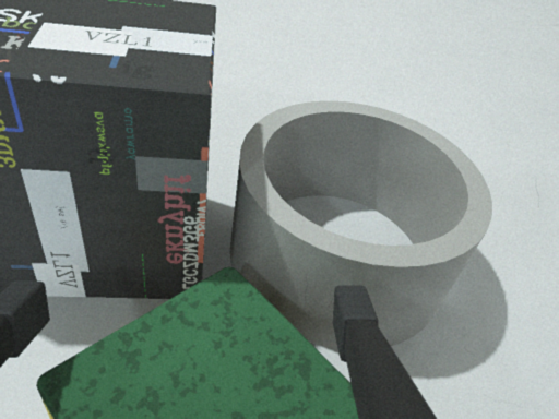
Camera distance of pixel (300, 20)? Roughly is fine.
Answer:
16in.
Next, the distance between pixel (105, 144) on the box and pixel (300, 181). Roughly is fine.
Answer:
4in.
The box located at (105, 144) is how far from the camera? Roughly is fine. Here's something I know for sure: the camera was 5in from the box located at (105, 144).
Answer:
5in.
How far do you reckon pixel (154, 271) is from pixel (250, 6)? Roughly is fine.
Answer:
11in.
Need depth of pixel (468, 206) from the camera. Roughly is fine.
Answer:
6in.
